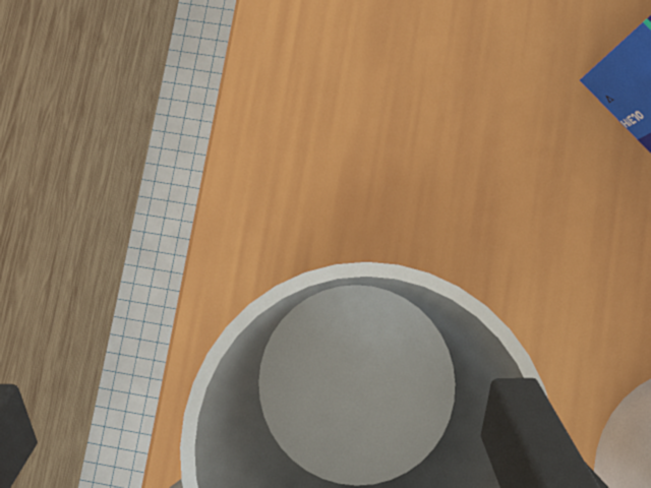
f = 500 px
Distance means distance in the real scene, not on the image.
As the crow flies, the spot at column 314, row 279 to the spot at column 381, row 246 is 9 centimetres.
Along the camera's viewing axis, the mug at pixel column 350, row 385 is 18 centimetres out.
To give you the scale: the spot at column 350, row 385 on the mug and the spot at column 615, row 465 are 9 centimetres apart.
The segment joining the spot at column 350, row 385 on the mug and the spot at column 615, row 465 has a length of 9 centimetres.
